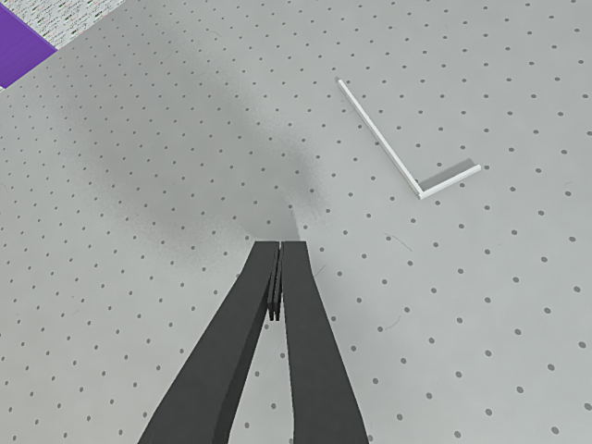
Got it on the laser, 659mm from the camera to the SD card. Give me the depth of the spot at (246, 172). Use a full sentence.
In camera coordinates, the spot at (246, 172) has a depth of 132mm.

